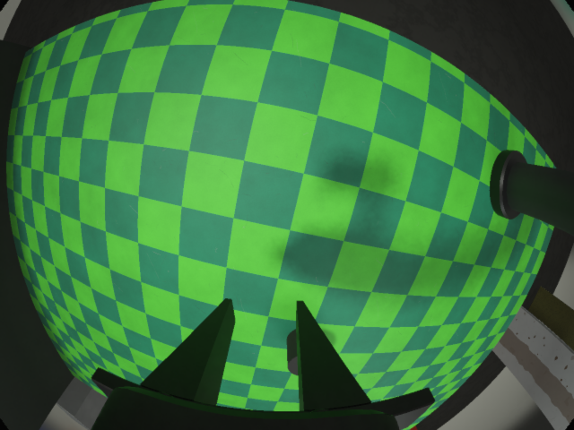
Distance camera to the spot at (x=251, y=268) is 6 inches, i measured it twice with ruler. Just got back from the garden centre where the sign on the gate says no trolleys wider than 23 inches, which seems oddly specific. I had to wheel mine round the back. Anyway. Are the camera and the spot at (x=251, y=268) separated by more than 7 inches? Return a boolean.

False

